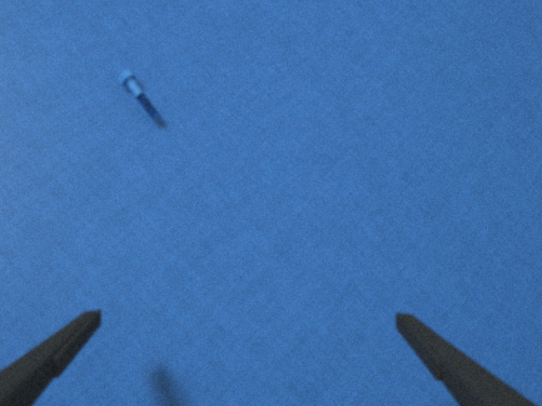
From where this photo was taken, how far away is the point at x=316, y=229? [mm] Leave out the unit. 201
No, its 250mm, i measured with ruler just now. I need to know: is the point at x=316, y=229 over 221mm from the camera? yes
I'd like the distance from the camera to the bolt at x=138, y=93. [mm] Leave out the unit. 240
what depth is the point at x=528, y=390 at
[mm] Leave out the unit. 254
